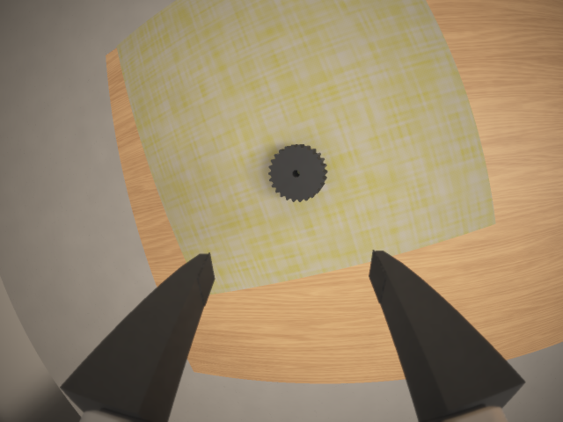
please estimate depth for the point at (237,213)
Maybe 302 mm.
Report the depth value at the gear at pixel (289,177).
That's 254 mm.
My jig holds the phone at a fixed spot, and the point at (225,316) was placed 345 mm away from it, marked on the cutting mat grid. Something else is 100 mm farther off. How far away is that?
It works out to 445 mm.
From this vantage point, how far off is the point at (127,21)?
Depth: 1062 mm.
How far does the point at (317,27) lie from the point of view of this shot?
Depth: 231 mm.
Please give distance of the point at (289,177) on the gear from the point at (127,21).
It comes to 1478 mm.
